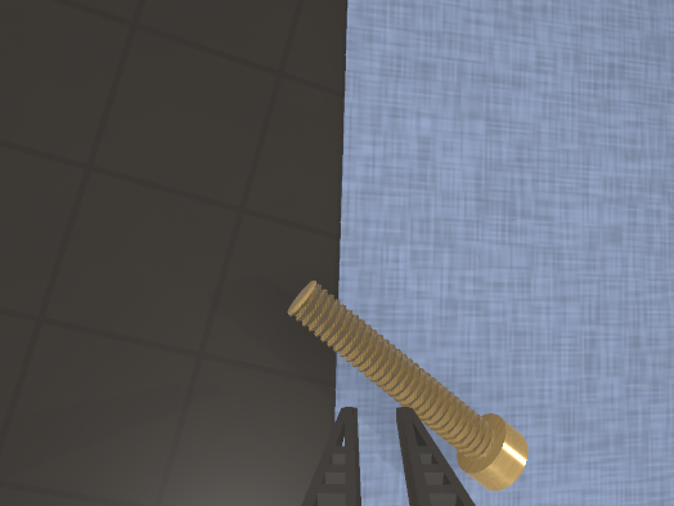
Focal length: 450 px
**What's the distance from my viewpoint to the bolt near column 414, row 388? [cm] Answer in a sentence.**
The distance from the camera to the bolt near column 414, row 388 is 16.3 cm.

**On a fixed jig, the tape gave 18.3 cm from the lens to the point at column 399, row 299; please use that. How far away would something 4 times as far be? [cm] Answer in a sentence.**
It works out to 73.2 cm.

